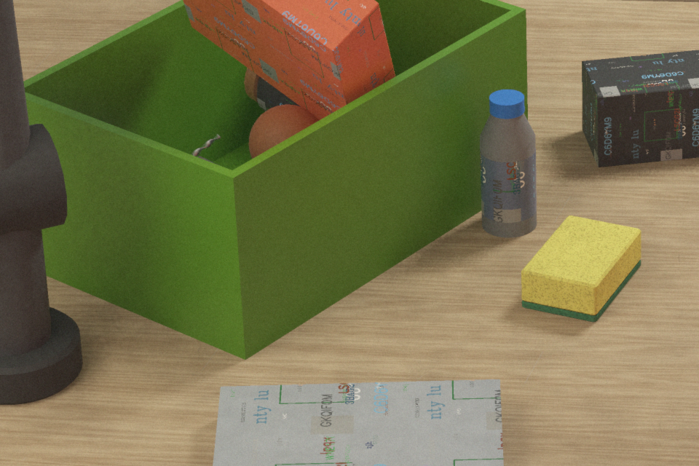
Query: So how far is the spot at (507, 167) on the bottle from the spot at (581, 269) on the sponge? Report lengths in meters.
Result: Close to 0.14 m.
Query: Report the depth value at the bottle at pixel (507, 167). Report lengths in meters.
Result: Looks like 2.79 m.
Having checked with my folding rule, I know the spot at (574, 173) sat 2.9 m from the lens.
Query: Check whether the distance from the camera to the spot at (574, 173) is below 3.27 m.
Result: yes
